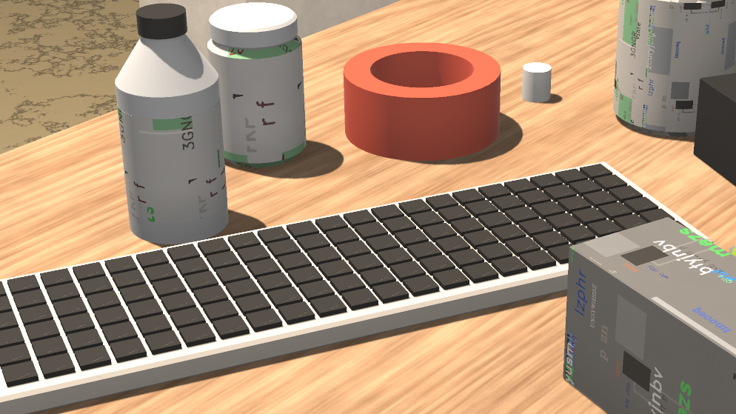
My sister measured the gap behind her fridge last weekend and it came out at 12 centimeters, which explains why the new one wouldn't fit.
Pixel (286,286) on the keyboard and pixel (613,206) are 22.4 centimeters apart.
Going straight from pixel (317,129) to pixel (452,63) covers 11.3 centimeters.
